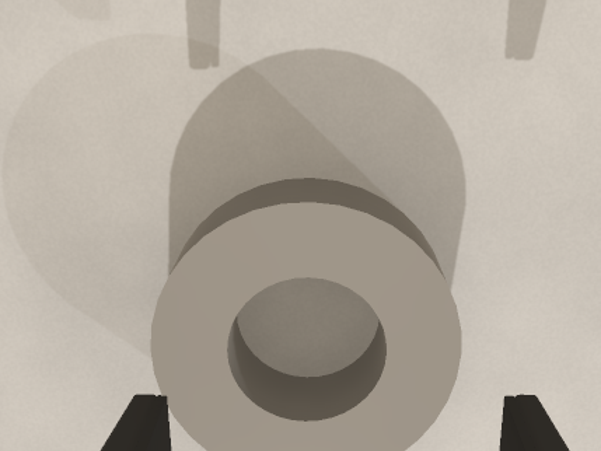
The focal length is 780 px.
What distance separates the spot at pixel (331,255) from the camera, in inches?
Around 5.9 in
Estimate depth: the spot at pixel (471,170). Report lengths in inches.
Around 6.4 in
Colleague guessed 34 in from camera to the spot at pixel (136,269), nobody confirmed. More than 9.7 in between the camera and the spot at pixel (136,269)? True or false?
False
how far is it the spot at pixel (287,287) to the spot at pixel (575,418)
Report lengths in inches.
Around 3 in
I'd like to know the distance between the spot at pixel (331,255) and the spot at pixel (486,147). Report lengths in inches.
Around 1.6 in
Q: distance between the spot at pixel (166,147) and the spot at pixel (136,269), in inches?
Around 1.1 in
